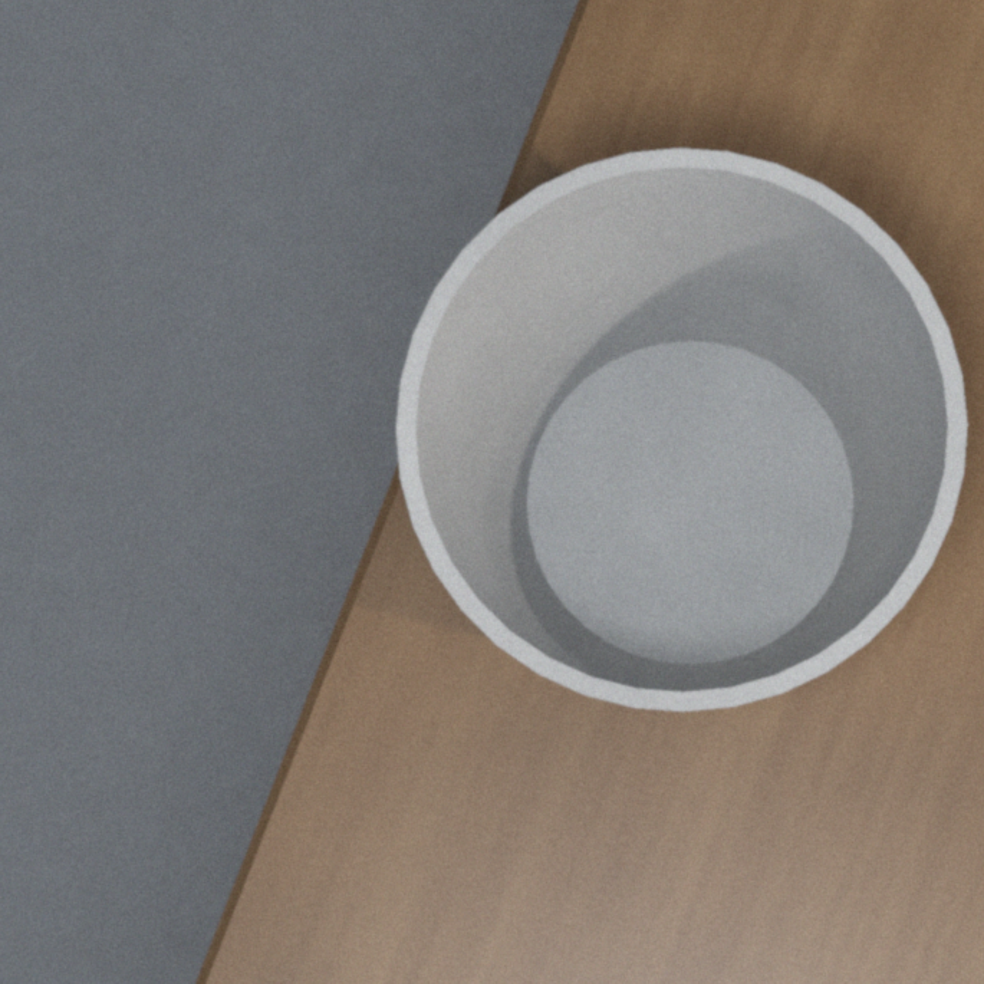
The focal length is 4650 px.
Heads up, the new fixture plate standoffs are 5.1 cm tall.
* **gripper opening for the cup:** 8.8 cm.
